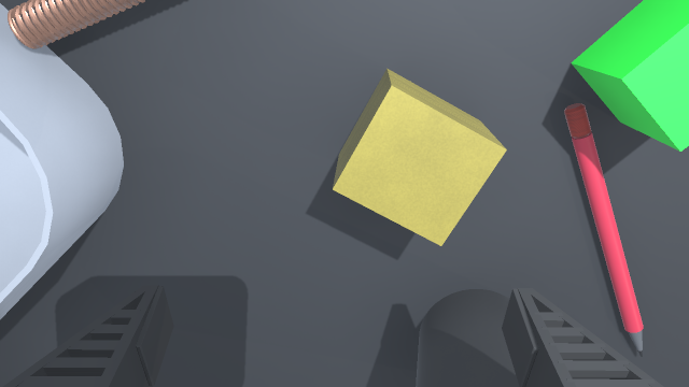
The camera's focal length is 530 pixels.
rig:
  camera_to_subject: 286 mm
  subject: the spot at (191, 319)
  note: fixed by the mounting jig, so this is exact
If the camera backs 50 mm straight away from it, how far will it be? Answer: 336 mm
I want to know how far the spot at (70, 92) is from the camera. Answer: 228 mm
